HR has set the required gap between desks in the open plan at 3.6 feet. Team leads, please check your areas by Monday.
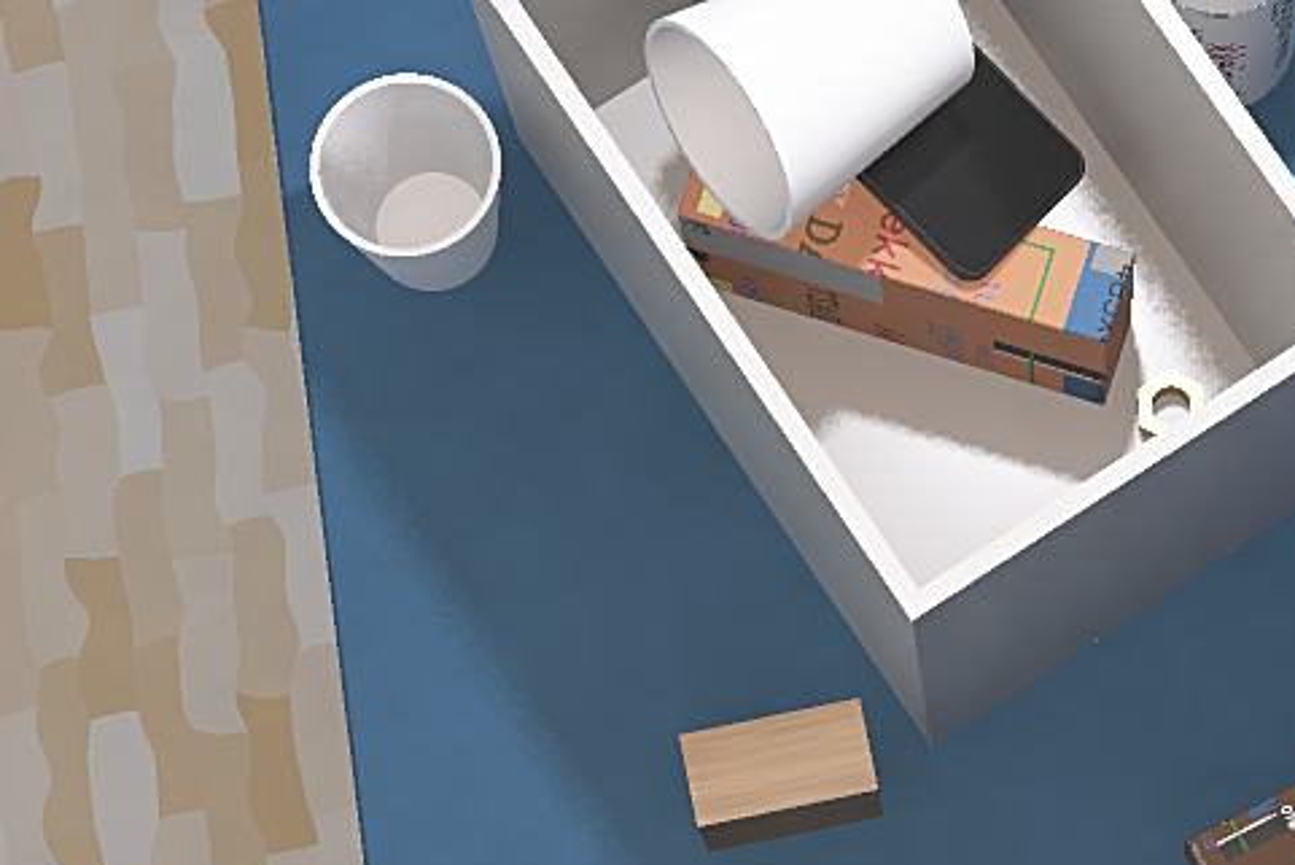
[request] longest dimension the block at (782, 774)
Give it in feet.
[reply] 0.2 feet.
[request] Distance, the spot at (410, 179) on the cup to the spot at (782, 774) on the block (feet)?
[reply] 1 foot.
